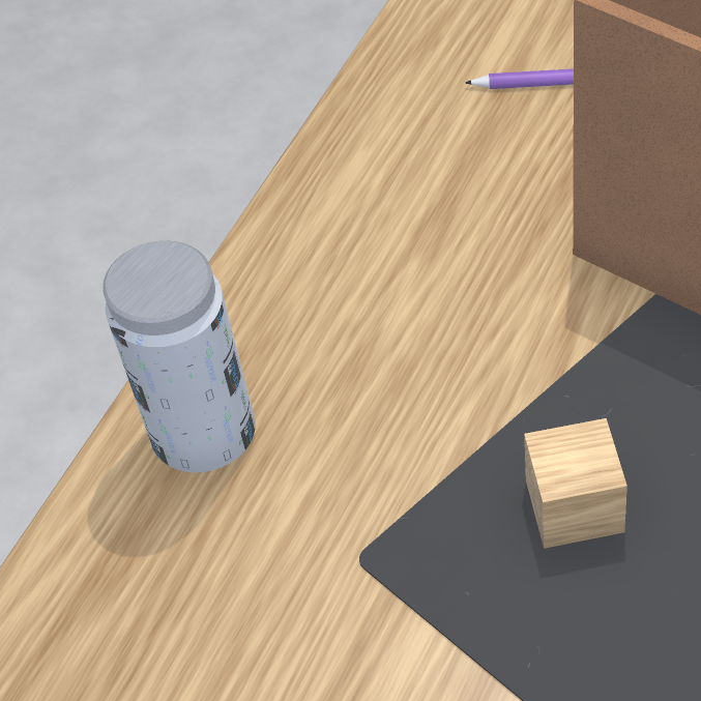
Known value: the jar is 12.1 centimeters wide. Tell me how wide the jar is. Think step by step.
Real span = 12.1 cm (given)
So the width is 12.1 cm.
